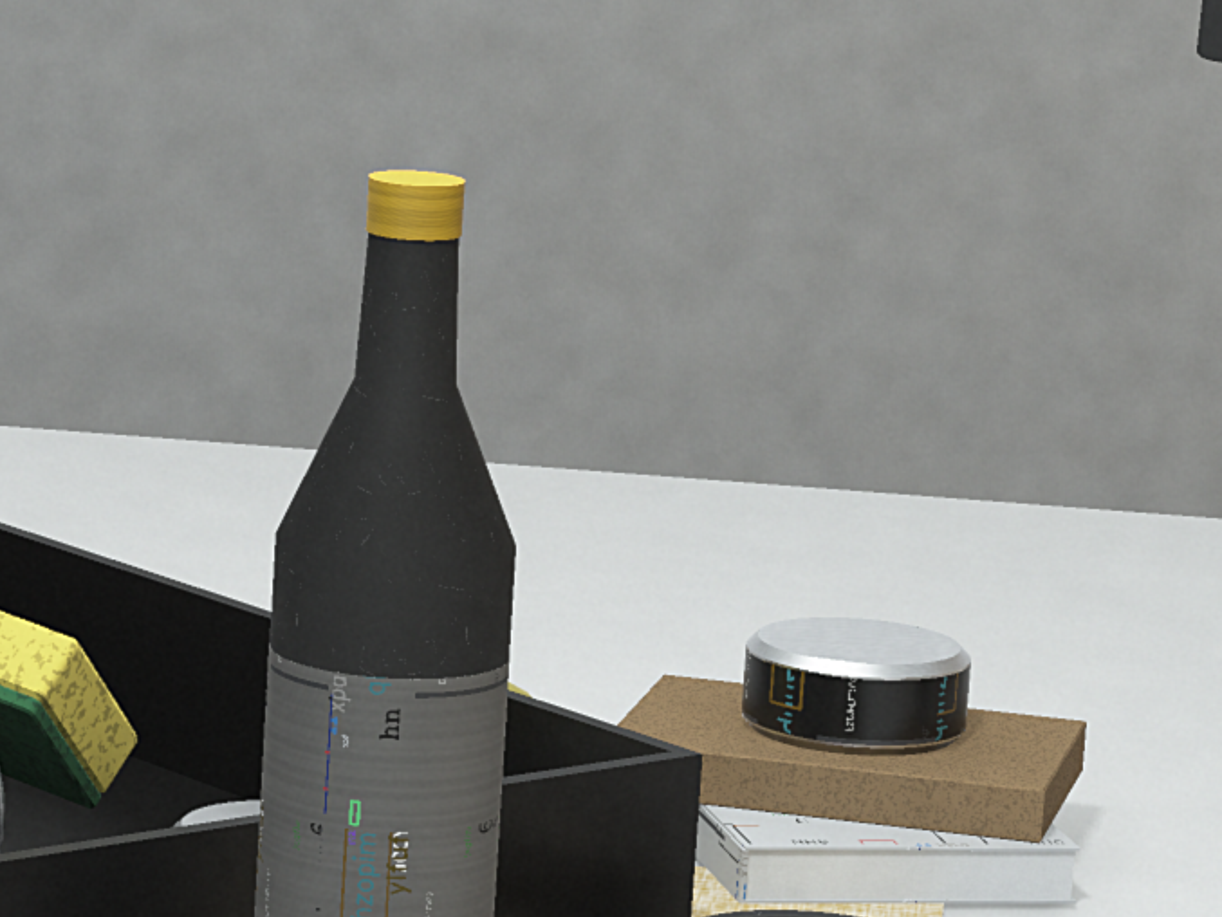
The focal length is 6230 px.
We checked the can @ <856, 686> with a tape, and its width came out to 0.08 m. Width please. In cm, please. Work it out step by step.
Actual size = 8.0 cm (from the question)
So the width is 8.0 cm.
